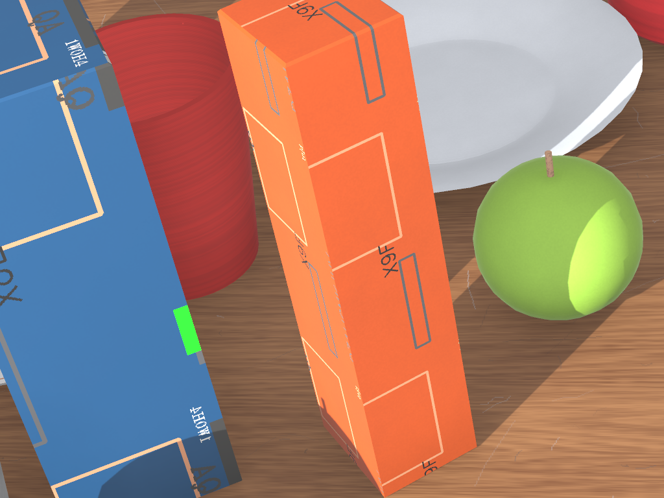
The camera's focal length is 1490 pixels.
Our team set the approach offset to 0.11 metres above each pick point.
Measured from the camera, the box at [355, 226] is 0.44 metres away.
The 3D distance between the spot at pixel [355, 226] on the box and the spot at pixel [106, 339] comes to 0.091 metres.
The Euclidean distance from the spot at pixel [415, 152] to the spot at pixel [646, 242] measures 0.181 metres.
